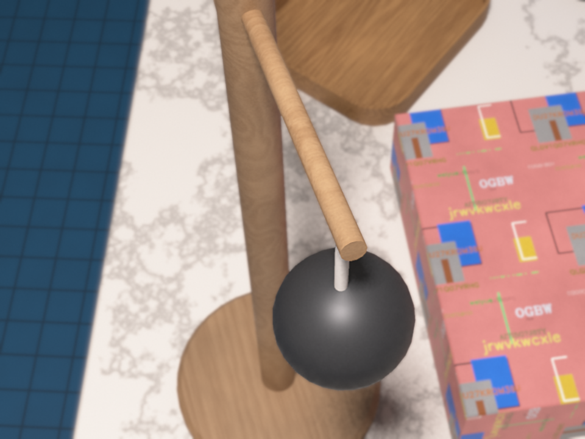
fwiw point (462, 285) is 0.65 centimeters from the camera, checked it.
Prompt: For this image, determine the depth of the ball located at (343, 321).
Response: Around 27.1 centimeters.

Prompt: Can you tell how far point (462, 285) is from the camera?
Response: That 0.65 centimeters doesn't fit this picture. I'd estimate 52.8 centimeters.

